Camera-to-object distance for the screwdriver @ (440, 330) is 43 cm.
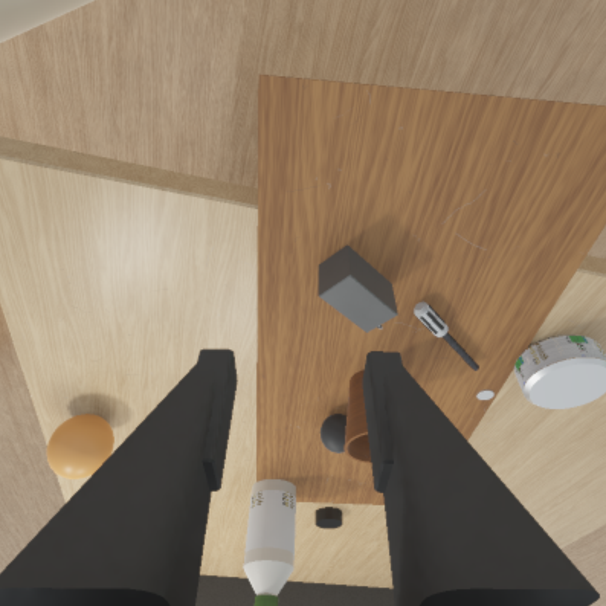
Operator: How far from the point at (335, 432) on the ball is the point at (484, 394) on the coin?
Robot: about 18.8 cm
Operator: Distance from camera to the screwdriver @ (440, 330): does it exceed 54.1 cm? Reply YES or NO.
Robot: NO
